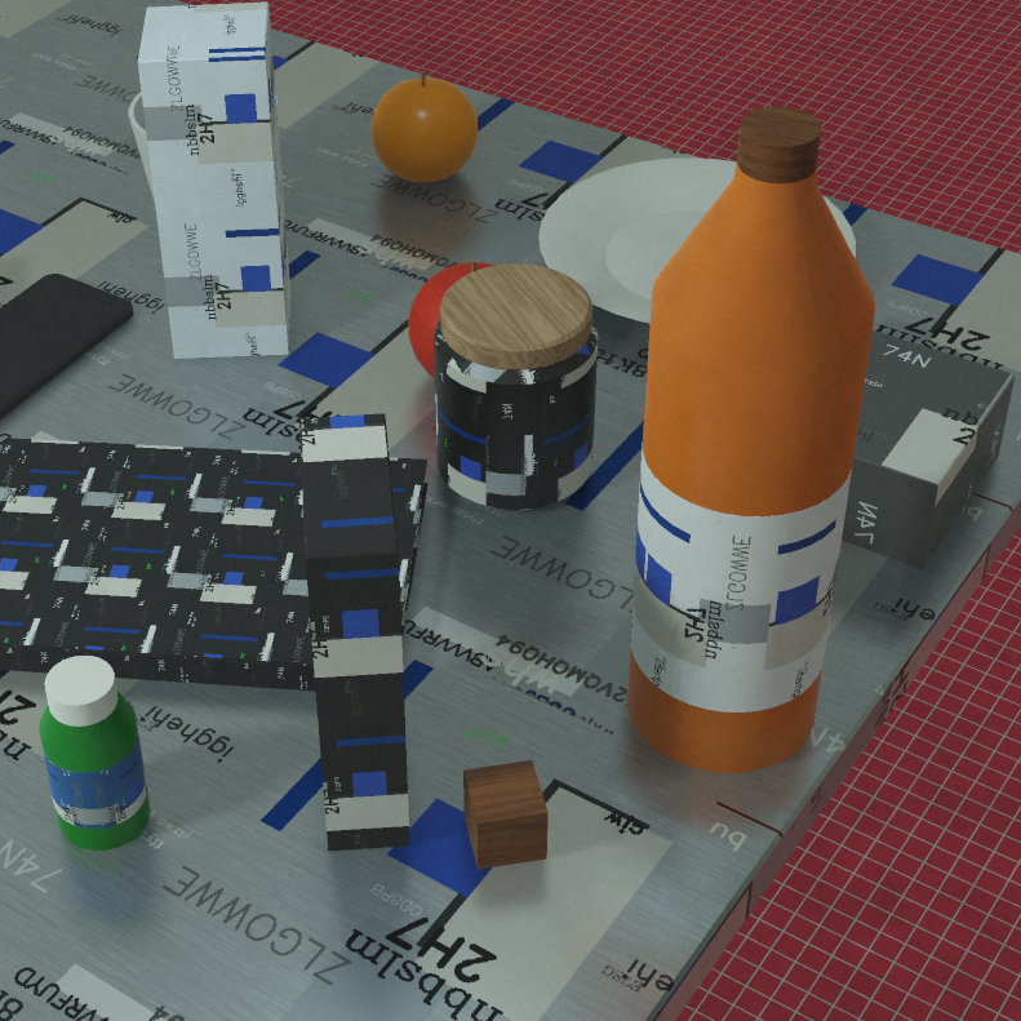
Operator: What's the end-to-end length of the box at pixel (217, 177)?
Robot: Roughly 205 mm at its longest.
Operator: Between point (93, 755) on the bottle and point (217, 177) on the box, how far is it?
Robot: About 378 mm apart.
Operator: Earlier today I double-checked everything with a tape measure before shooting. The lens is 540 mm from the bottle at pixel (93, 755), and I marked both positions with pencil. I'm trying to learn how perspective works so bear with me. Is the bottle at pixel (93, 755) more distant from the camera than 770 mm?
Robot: no
